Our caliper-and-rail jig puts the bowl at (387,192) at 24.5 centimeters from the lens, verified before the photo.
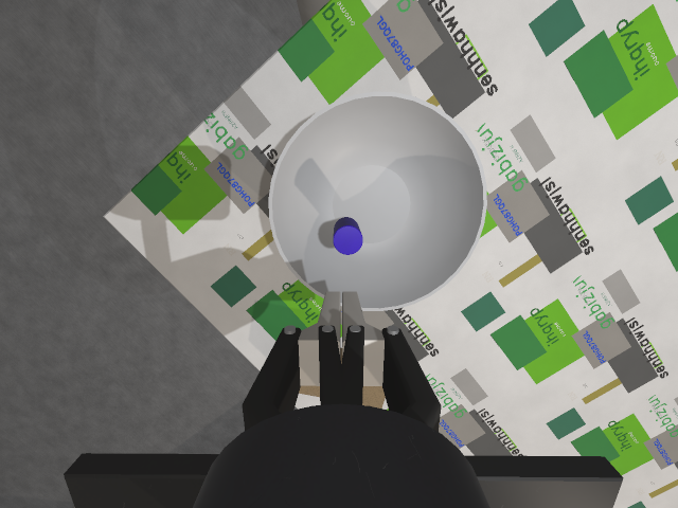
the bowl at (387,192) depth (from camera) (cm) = 24.5
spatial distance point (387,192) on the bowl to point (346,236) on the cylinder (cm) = 6.1
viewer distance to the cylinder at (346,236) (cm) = 21
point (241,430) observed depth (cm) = 105.6
